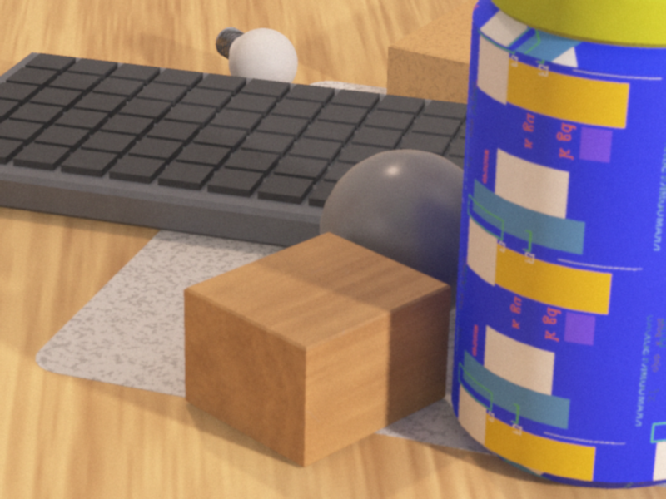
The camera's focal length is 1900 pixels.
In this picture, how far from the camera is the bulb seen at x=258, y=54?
79.4 cm

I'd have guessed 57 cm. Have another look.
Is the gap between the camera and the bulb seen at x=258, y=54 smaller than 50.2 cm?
no

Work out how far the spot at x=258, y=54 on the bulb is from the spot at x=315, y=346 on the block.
28.9 cm

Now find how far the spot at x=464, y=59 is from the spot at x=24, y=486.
32.4 cm

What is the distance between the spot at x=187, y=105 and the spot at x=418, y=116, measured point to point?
9.2 cm

